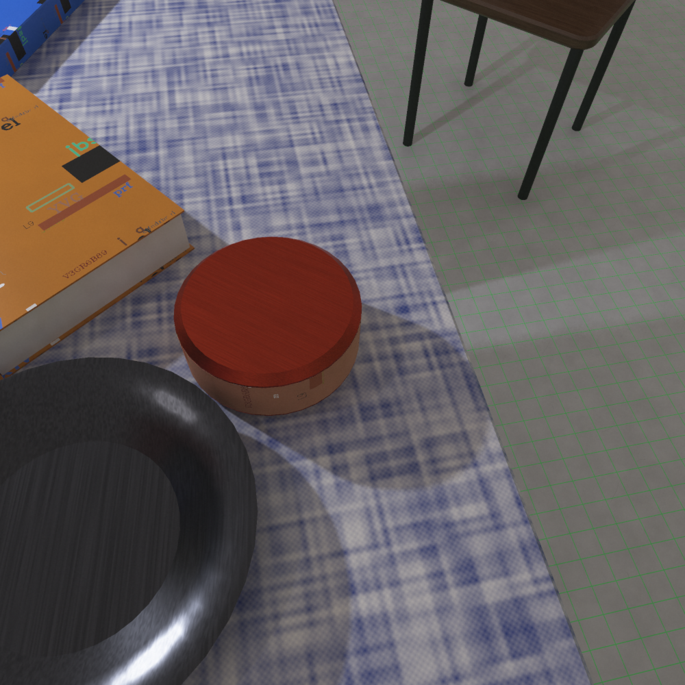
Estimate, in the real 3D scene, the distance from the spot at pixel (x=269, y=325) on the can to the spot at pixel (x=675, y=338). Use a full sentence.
As the crow flies, the spot at pixel (x=269, y=325) on the can to the spot at pixel (x=675, y=338) is 1392 mm.
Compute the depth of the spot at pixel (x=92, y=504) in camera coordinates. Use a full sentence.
Along the camera's viewing axis, the spot at pixel (x=92, y=504) is 241 mm out.
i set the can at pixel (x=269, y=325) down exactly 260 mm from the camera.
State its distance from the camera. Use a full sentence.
Seen from the camera, the can at pixel (x=269, y=325) lies at a depth of 260 mm.
